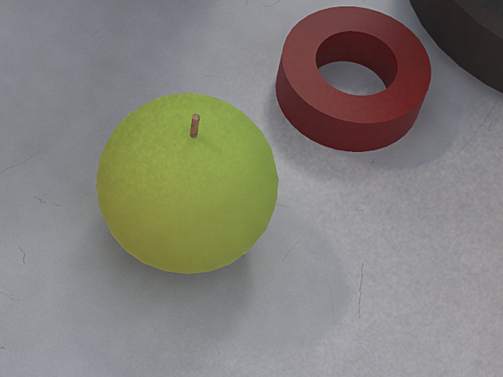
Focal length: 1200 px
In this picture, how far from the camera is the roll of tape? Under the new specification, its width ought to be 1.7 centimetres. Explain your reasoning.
Physical size: about 5.7 cm
Opposite edges: (280, 57), (423, 100)
Size in the image = sqrt((423 - 280)^2 + (100 - 57)^2) = 149 px
Distance = focal length * physical size / size in the image = 1200 * 5.7 / 149 = 45.9 cm
